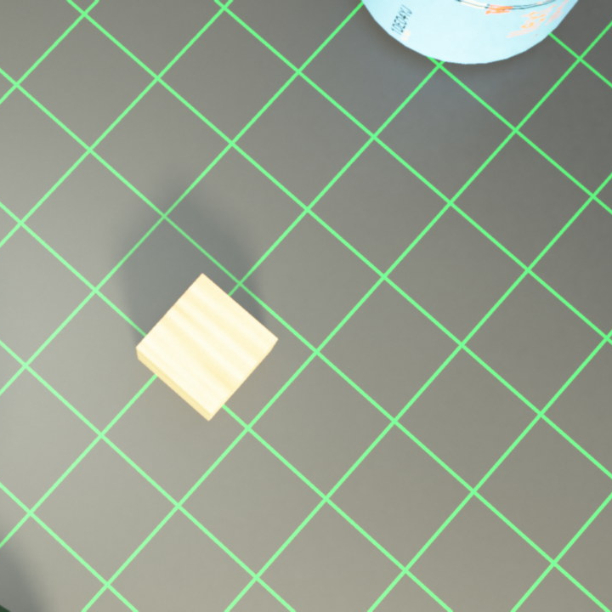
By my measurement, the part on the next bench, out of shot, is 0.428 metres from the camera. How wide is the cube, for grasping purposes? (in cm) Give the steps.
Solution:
Distance: about 43.3 cm
Endpoints: (167, 313), (243, 380)
Size in pixels = sqrt((243 - 167)^2 + (380 - 313)^2) = 101 px
Focal length: about 1370 px
Actual size = distance * size in pixels / focal length = 43.3 * 101 / 1370 = 3.2 cm
